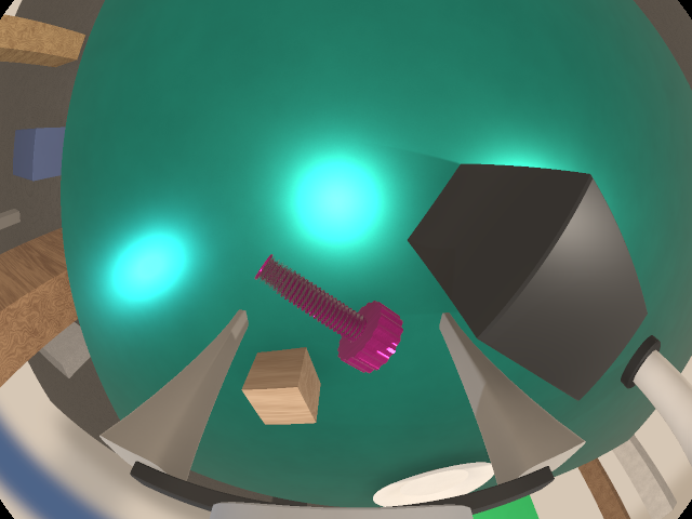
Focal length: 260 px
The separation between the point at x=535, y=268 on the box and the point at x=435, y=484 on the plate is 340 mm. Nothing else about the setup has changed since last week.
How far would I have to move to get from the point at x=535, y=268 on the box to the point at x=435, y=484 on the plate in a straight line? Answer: 340 mm
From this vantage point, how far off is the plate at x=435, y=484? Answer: 227 mm
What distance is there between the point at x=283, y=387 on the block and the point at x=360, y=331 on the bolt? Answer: 50 mm
